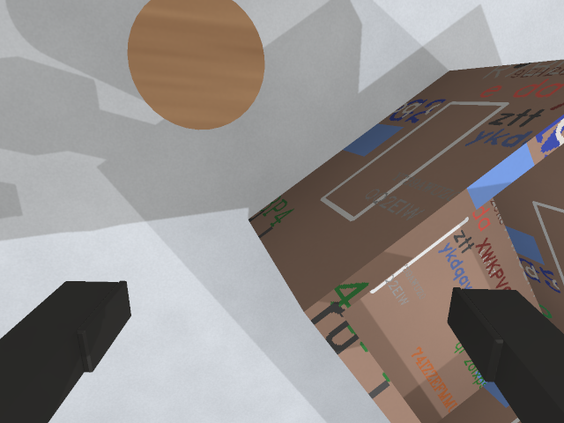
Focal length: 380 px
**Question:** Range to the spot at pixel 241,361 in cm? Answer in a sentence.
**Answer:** The spot at pixel 241,361 is at a depth of 15.1 centimeters.

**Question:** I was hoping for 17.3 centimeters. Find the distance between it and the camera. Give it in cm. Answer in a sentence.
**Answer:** Seen from the camera, the spot at pixel 241,361 lies at a depth of 15.1 centimeters.

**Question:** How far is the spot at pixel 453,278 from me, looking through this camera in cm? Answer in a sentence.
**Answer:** In camera coordinates, the spot at pixel 453,278 has a depth of 16.3 centimeters.

